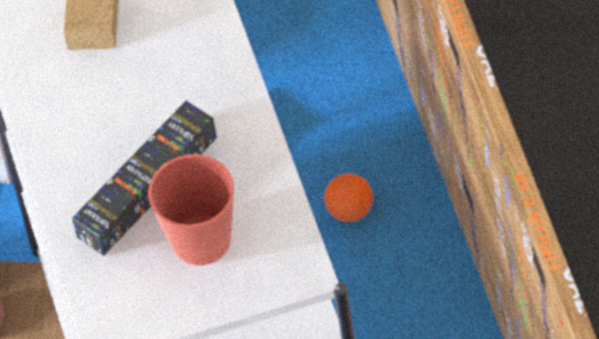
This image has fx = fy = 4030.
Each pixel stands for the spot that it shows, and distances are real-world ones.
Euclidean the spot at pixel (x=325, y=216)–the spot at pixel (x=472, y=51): 58 centimeters.
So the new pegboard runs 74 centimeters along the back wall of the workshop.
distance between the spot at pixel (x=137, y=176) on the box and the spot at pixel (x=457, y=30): 42 centimeters.
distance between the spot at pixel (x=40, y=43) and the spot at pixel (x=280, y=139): 31 centimeters.
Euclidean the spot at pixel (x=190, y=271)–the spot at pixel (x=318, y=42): 88 centimeters.
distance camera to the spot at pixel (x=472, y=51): 449 centimeters.
